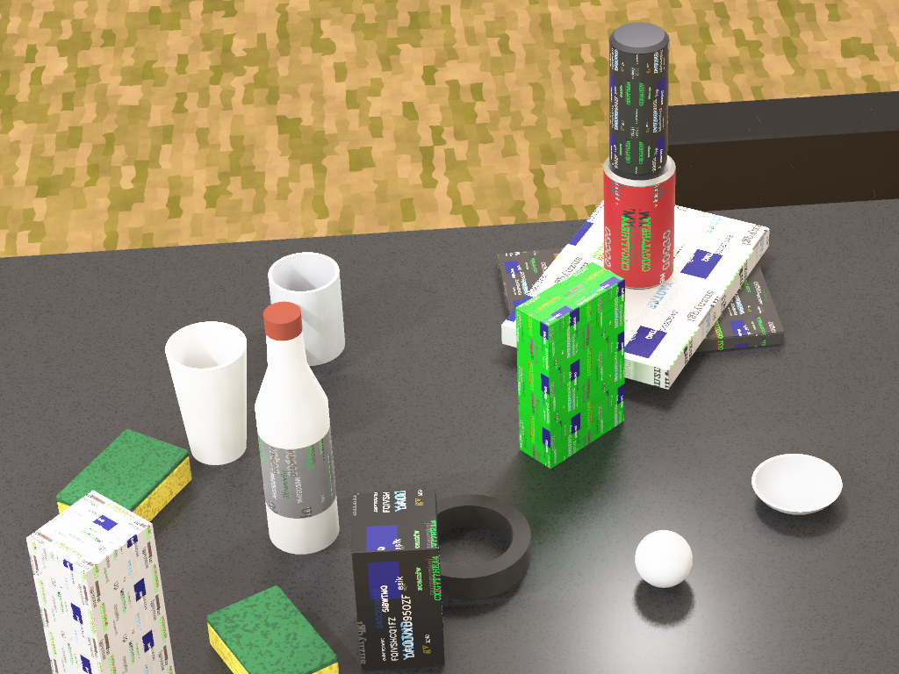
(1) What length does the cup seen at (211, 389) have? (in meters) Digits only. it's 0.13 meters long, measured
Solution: 0.13
